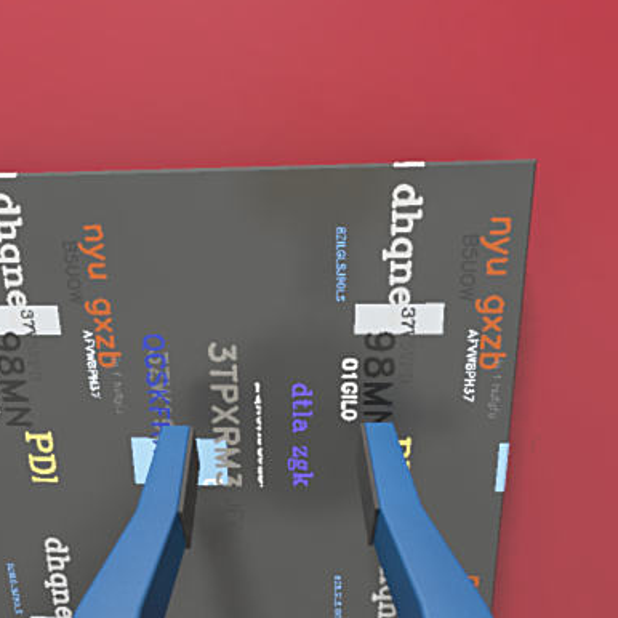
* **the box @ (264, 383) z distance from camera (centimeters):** 14.3
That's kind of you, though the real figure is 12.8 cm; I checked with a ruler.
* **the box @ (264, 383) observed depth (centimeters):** 12.8
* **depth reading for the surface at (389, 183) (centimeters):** 11.8
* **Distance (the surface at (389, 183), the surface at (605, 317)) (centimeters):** 6.9
